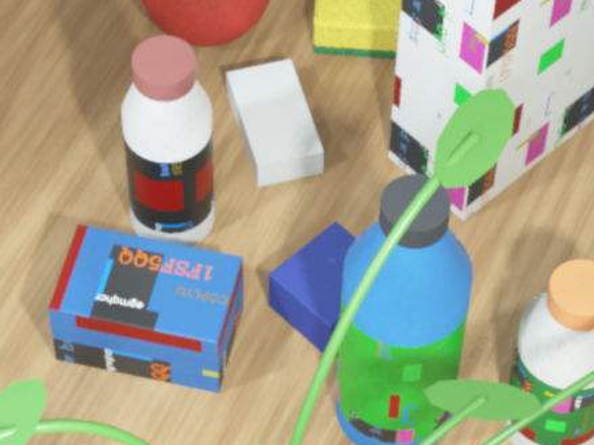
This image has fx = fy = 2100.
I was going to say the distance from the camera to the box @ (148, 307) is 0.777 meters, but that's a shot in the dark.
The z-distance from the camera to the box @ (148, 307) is 1.004 meters.
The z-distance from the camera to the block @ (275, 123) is 1.106 meters.
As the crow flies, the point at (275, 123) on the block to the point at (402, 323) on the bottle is 0.222 meters.
